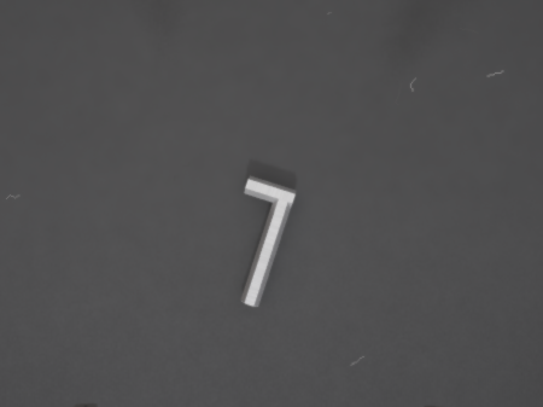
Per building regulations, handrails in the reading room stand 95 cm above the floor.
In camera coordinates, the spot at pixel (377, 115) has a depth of 21 cm.
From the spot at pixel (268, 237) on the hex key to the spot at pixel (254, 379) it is 6 cm.
